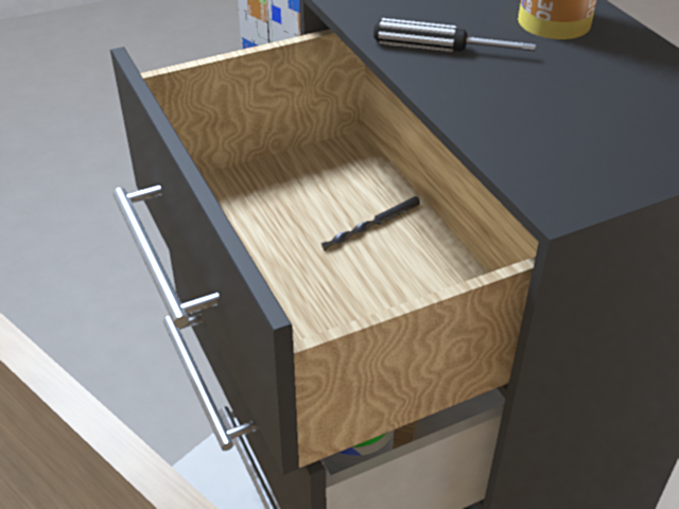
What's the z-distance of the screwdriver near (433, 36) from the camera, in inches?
Around 26.9 inches
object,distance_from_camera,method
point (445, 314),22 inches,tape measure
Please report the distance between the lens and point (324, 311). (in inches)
Around 27.5 inches
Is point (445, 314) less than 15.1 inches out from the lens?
No
